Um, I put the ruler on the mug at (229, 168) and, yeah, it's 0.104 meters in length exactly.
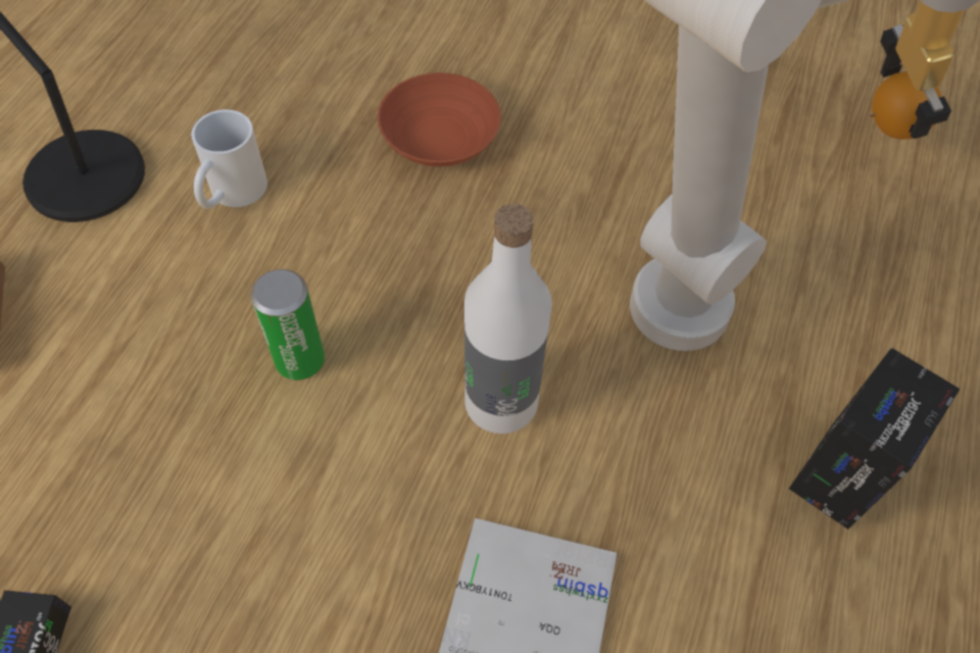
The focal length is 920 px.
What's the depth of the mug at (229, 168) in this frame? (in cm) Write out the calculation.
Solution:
Actual size = 10.4 cm (from the question)
Endpoints: (225, 110), (231, 206)
Apparent size = √((231 − 225)² + (206 − 110)²) = 96 px
Depth = focal length × actual size ÷ apparent size = 920 × 10.4 ÷ 96 = 99.7 cm
